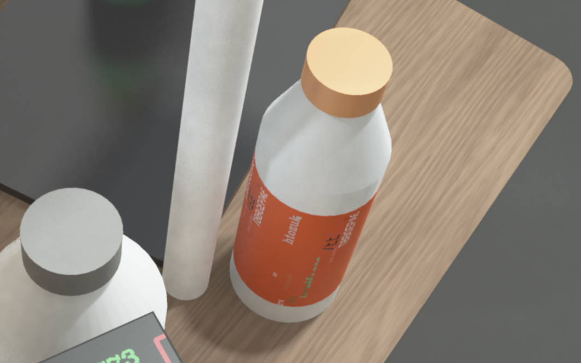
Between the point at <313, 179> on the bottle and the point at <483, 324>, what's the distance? ~14.6 cm
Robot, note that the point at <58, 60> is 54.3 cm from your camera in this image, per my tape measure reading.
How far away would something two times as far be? 108.6 cm
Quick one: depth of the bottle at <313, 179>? ~40.1 cm
